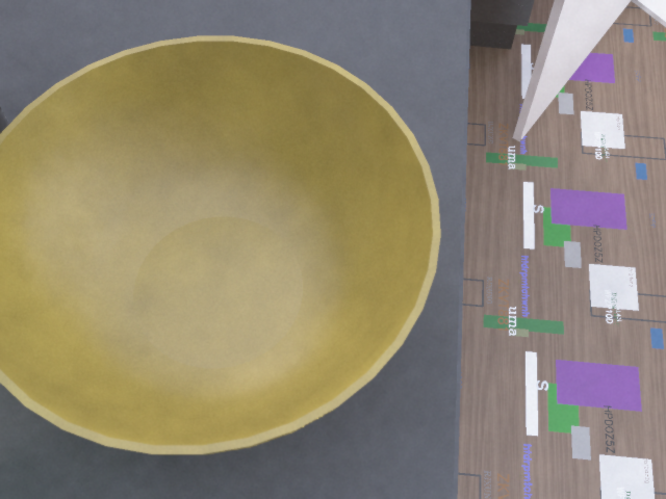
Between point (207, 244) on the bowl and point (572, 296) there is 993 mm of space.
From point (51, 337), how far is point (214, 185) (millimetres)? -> 106 mm
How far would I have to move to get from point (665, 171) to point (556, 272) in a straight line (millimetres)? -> 279 mm
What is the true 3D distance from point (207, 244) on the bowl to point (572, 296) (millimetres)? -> 993 mm
